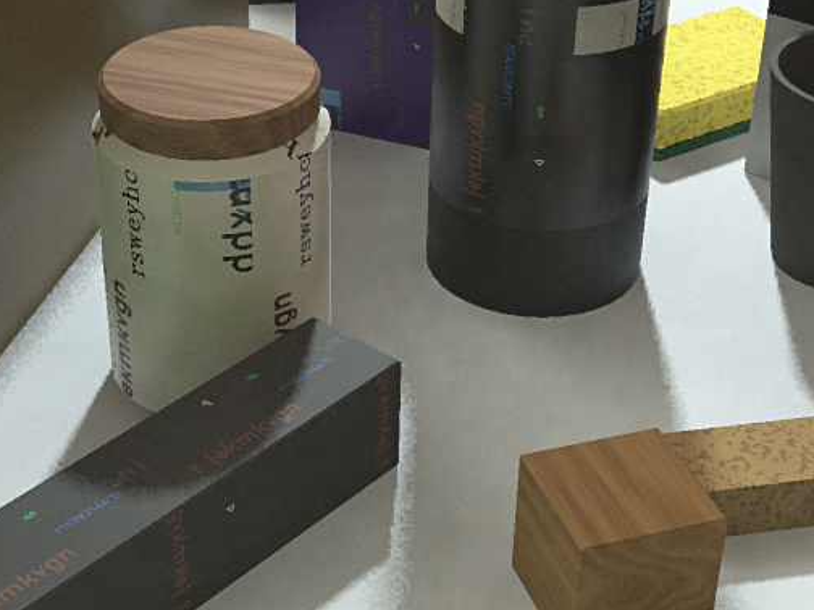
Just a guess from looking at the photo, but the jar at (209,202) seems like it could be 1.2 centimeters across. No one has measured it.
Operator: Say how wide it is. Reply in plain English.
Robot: Maybe 7.9 centimeters.
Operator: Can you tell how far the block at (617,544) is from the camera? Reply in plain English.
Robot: The camera is 51.7 centimeters from the block at (617,544).
